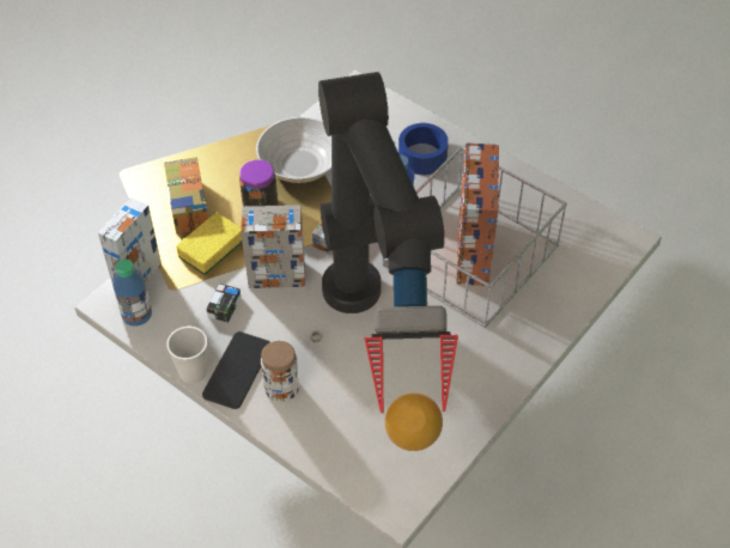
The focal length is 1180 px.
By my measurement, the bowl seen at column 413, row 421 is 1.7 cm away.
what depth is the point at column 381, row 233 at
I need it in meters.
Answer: ~1.78 m
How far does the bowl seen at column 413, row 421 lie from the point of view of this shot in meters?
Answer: About 1.7 m, going by the photo. Is 1.7 cm a typo?
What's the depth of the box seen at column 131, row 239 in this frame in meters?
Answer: ~2.09 m
